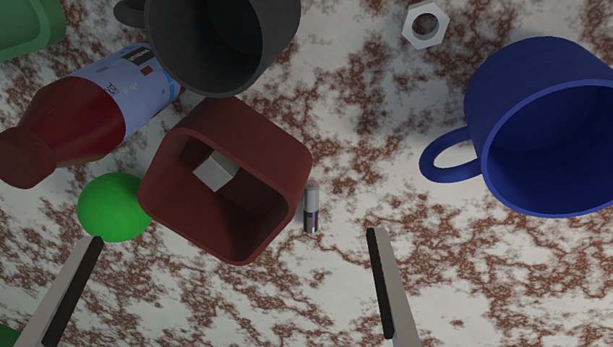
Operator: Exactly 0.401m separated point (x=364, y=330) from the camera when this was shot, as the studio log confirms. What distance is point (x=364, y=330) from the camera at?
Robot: 0.401m
